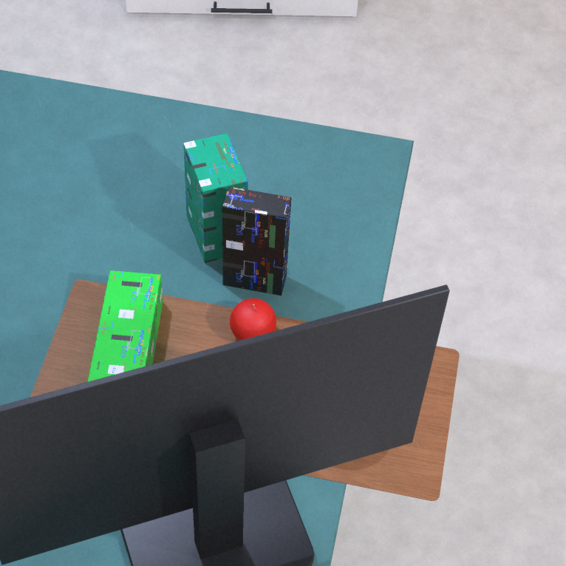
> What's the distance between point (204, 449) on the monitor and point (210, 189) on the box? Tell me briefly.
Looks like 0.49 m.
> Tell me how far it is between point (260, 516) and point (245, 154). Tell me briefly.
roughly 0.63 m
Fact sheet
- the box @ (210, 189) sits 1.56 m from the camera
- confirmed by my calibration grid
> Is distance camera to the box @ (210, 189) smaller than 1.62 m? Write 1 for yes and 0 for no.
1
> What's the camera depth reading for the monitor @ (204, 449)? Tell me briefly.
The camera is 1.2 m from the monitor @ (204, 449).
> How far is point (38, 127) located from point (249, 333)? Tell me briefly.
It comes to 0.51 m.
